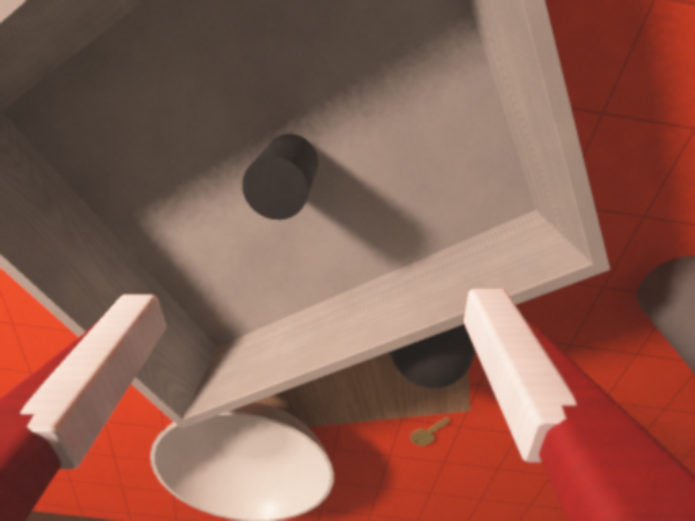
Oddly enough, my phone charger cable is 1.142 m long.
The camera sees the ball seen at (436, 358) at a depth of 0.23 m.
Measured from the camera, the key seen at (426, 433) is 0.344 m away.
